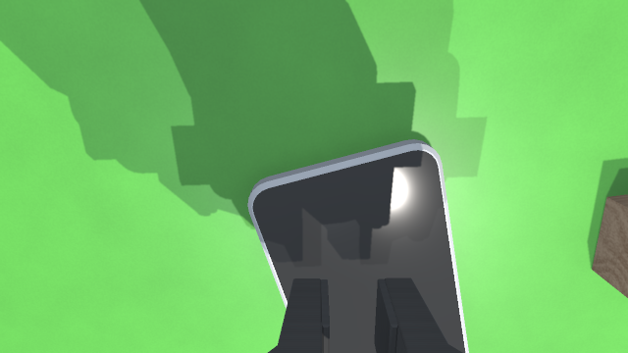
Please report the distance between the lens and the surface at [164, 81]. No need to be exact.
~0.12 metres
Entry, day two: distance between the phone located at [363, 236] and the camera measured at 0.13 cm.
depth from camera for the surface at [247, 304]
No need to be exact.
~0.15 metres
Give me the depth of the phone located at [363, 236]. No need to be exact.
That 0.13 cm doesn't fit this picture. I'd estimate 0.13 metres.
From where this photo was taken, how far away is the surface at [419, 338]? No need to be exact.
~0.08 metres
